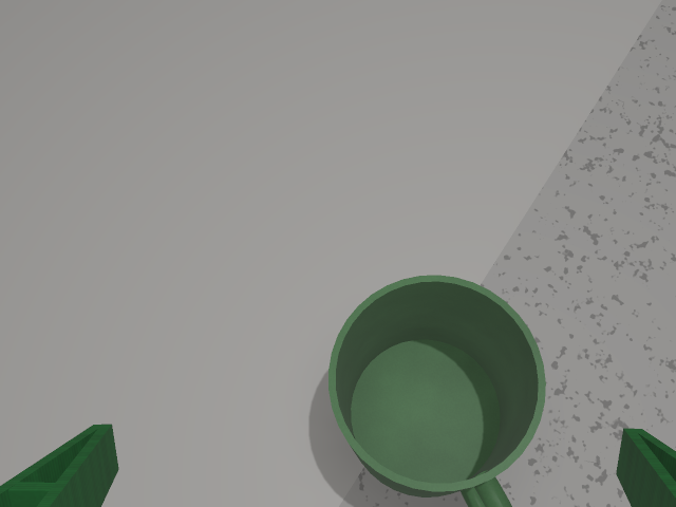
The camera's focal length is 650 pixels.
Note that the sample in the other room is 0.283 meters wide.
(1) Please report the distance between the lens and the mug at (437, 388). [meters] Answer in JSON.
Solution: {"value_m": 0.363}
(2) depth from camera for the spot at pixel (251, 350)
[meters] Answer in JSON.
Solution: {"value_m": 0.385}
